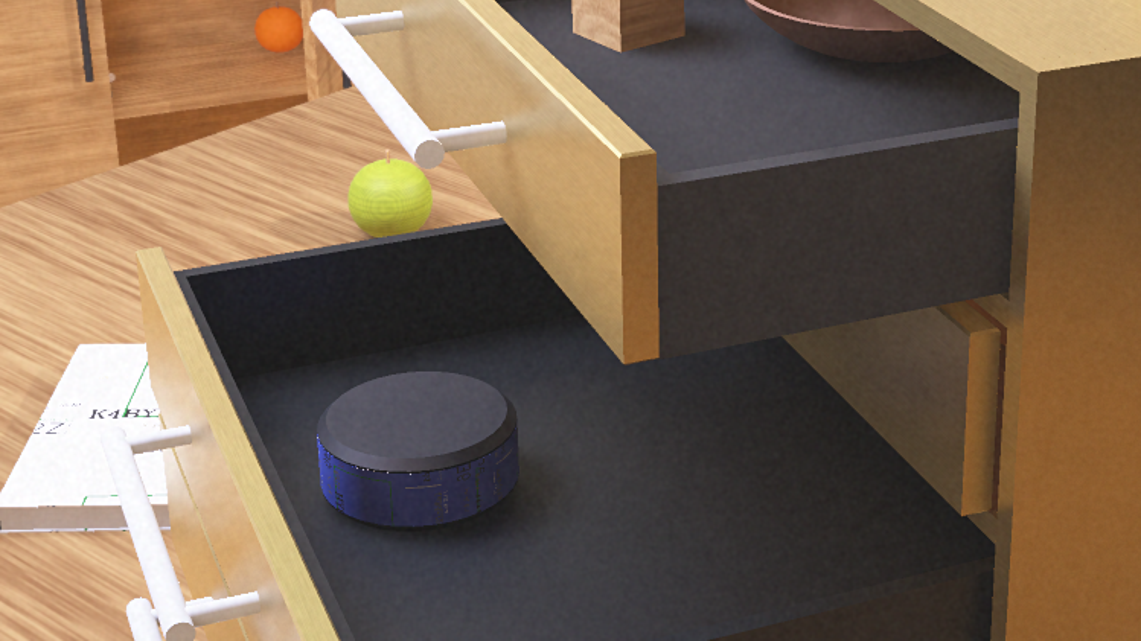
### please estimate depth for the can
907 mm.

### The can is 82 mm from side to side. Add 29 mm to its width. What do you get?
It works out to 111 mm.

